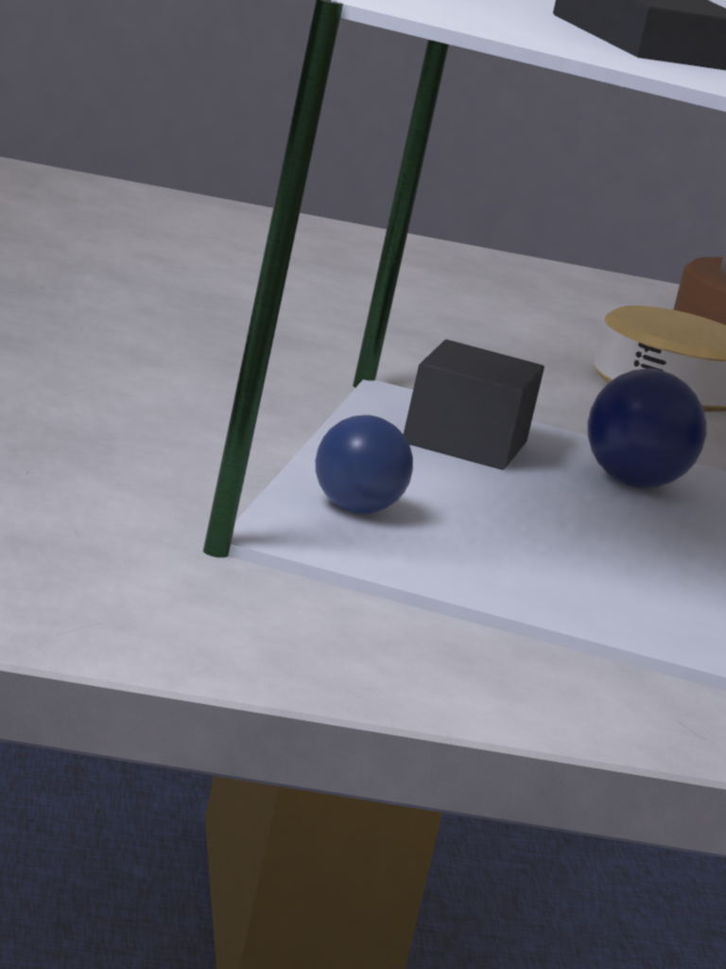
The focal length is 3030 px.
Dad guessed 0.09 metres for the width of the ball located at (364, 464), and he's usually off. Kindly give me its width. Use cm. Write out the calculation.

Distance ≈ 131.0 cm
Edge pixels: (329, 498), (398, 429)
Size in pixels = √((398 - 329)² + (498 - 429)²) = 98 px
Real size = distance · size in pixels / focal length = 131.0 · 98 / 3030 = 4.2 cm
